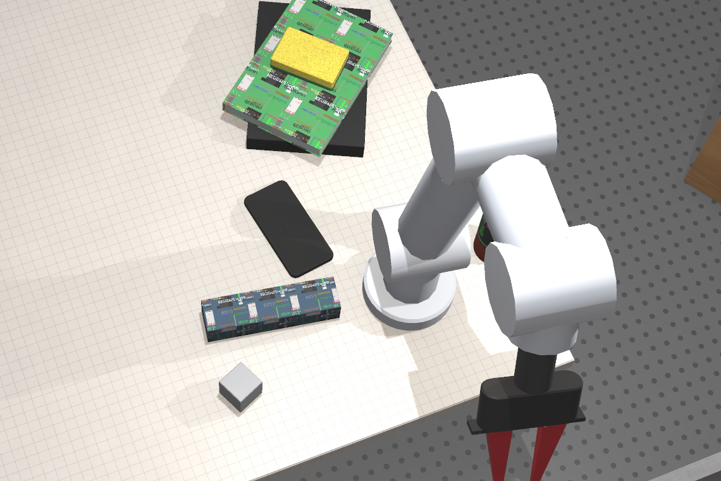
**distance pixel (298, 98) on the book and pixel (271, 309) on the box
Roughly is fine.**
Close to 0.3 m.

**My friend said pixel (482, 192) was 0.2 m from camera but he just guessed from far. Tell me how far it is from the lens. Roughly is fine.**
Pixel (482, 192) sits about 1.5 m away.

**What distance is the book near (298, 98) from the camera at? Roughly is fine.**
About 2.1 m.

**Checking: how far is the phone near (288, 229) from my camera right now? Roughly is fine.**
About 2.1 m.

